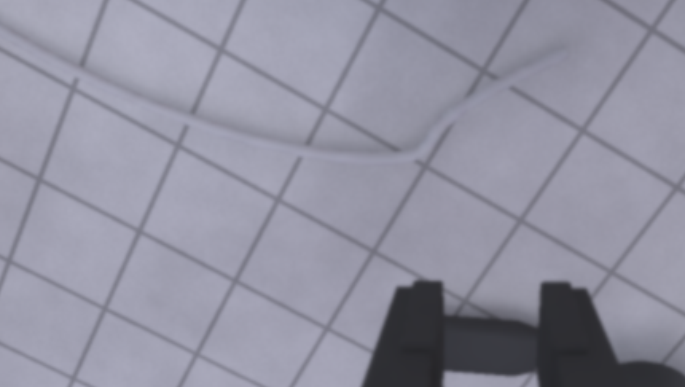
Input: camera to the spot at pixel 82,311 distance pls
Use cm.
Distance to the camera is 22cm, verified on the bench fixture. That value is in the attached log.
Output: 22
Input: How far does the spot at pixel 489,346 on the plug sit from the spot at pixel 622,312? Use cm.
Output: 4.1
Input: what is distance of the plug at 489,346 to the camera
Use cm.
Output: 18.2
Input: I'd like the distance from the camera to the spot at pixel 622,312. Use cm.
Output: 17.6
